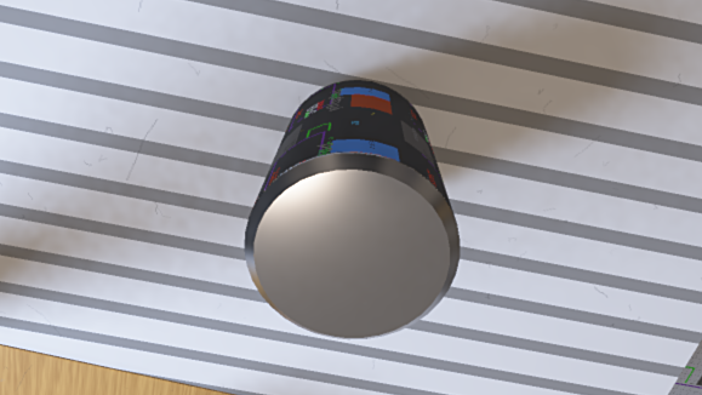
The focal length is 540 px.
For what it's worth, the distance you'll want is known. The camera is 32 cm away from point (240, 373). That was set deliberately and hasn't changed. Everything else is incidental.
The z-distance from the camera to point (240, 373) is 32 cm.
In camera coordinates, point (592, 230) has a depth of 27 cm.
